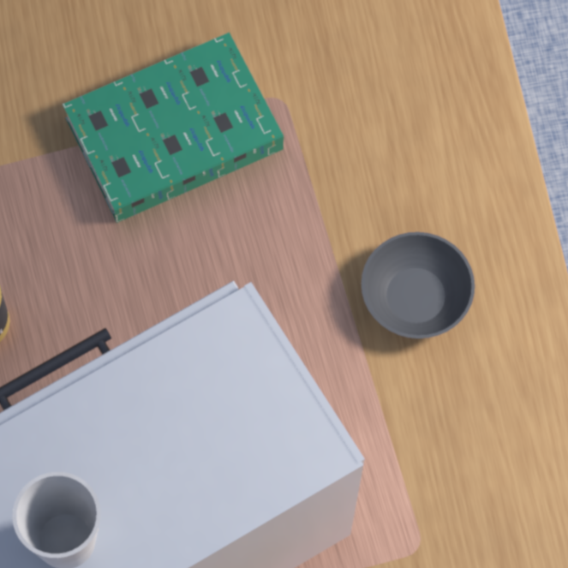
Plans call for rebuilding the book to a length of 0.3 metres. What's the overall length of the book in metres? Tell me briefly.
That's around 0.17 metres.
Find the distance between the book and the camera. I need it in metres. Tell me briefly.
Looks like 1.98 metres.
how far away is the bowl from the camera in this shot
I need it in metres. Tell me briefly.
1.96 metres from the camera.
